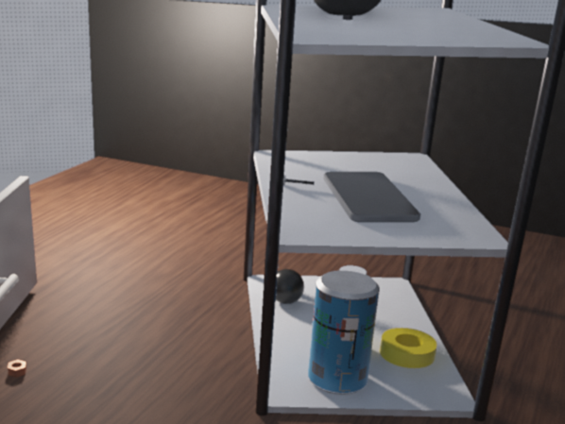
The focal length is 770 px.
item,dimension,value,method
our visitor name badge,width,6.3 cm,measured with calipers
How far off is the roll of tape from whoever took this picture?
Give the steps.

True size ≈ 6.1 cm
Endpoints: (381, 343), (435, 352)
Size in the image = √((435 − 381)² + (352 − 343)²) = 55 px
Distance = focal length × true size / size in the image = 770 × 6.1 / 55 = 85.4 cm
